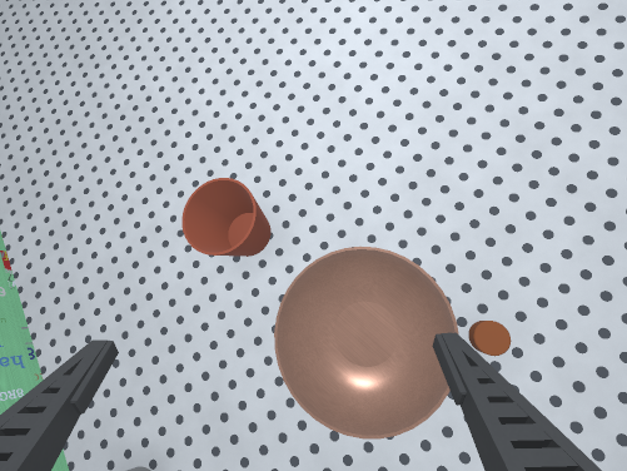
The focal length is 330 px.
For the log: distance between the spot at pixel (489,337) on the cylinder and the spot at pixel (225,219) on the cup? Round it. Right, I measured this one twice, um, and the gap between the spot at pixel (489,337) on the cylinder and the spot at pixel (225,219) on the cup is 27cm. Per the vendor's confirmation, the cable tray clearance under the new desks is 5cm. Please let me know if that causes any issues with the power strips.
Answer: 27cm
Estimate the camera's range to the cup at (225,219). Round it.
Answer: 36cm
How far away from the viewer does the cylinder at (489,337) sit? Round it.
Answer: 27cm
